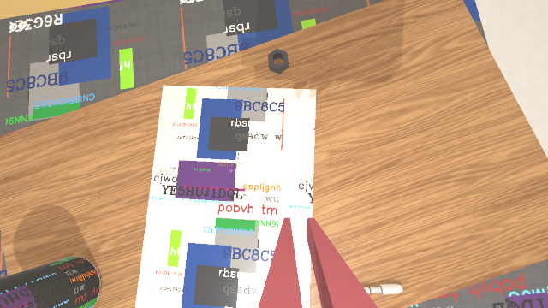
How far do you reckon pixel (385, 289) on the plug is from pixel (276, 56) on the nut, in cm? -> about 31.3 cm
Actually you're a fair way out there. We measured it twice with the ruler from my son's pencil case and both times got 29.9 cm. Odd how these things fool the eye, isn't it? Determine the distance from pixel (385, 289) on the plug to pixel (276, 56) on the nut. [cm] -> 29.9 cm
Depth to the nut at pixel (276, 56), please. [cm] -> about 30.8 cm
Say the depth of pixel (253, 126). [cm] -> about 30.2 cm
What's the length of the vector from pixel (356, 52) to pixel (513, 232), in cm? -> about 27.3 cm
